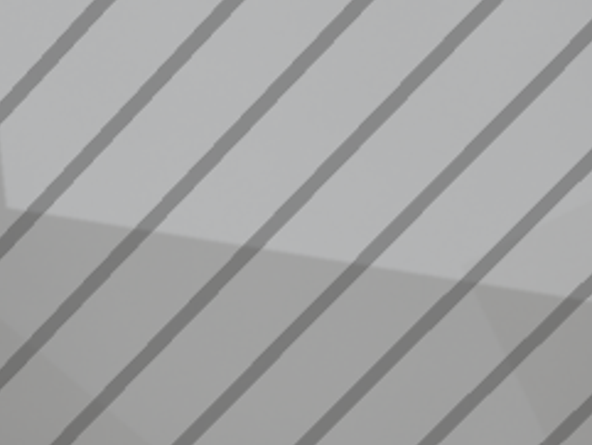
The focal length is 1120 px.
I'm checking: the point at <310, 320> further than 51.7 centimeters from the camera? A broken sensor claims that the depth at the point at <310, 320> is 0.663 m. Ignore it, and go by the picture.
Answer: No
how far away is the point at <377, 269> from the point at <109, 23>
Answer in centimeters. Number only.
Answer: 4.9
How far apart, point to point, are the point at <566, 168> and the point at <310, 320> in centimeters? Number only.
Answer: 4.1
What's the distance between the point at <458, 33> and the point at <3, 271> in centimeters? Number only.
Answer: 7
